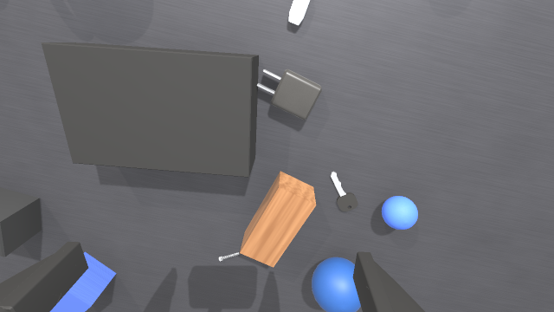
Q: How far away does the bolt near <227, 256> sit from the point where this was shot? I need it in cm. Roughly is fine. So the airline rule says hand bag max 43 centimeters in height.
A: 31
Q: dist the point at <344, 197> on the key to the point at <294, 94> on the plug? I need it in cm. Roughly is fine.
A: 12
